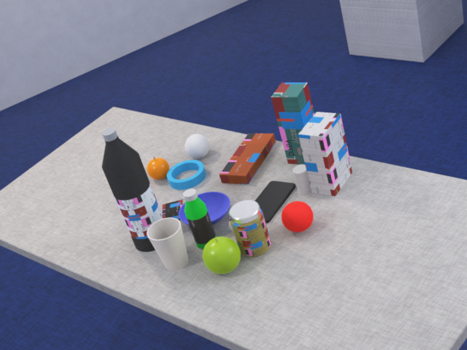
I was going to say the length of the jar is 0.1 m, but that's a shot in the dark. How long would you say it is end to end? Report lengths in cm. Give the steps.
Distance from the camera ≈ 170.1 cm
Edge pixels: (241, 201), (258, 255)
Apparent size = √((258 − 241)² + (255 − 201)²) = 57 px
Focal length ≈ 780 px
True size = distance from the camera × apparent size / focal length = 170.1 × 57 / 780 = 12.4 cm
